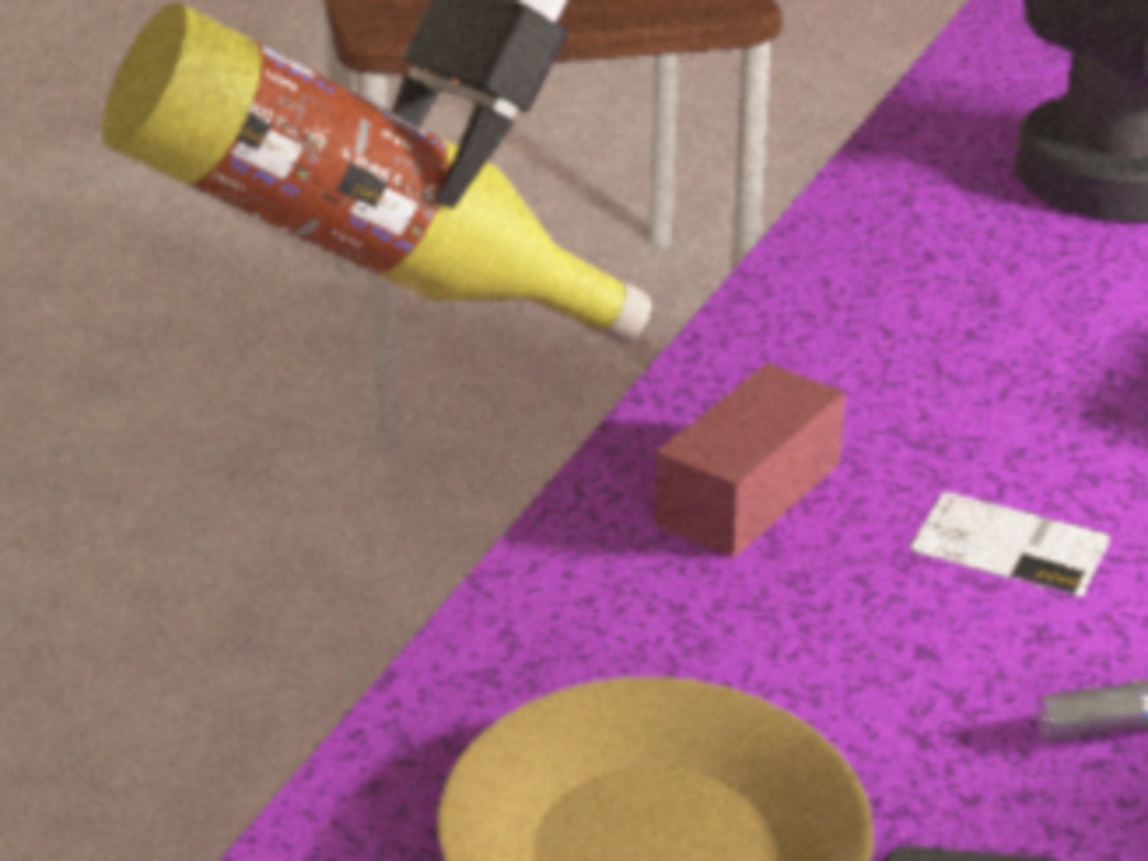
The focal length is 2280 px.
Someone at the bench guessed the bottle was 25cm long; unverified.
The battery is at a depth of 100cm.
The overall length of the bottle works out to 31cm.
